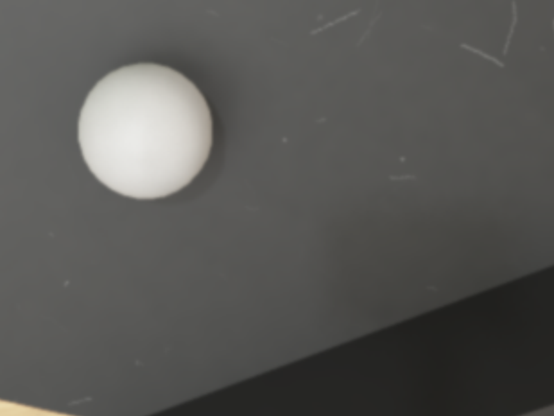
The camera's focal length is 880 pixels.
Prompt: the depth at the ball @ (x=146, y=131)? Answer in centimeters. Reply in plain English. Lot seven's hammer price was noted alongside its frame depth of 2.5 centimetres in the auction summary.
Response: About 24.4 cm.

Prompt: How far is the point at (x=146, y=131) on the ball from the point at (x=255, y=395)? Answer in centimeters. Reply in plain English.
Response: They're about 11.7 cm apart.

